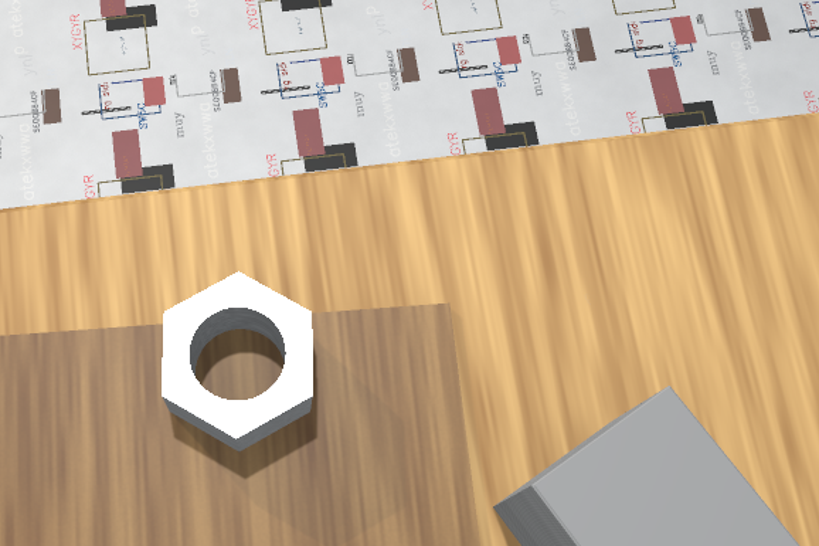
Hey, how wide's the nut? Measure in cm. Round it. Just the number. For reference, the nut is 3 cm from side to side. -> 3
